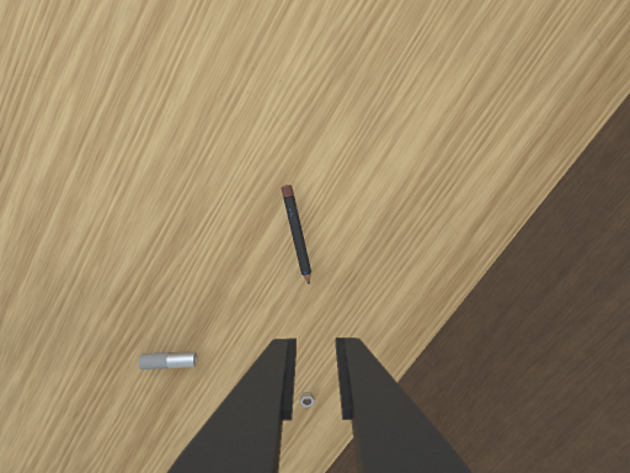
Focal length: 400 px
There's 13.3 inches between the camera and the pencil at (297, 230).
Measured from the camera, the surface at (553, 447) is 66.7 inches away.
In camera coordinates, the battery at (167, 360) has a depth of 14.6 inches.
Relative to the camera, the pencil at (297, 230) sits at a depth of 13.3 inches.
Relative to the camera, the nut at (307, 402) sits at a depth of 15.9 inches.
